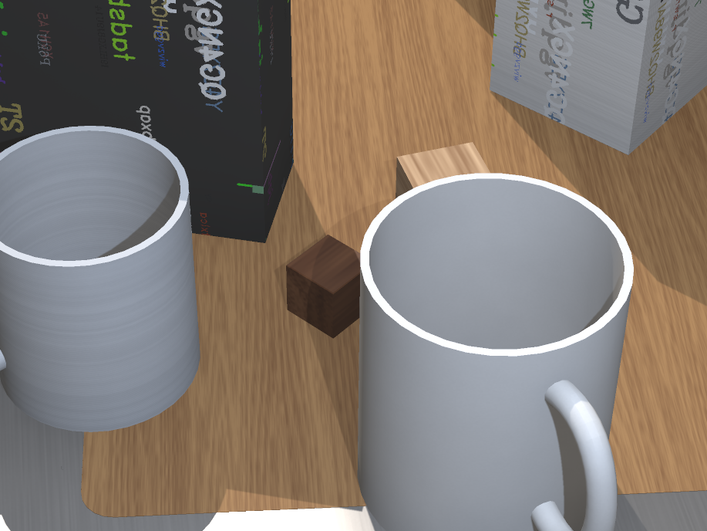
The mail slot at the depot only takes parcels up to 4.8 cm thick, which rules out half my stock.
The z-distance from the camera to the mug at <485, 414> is 58.8 cm.
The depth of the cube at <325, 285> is 71.1 cm.
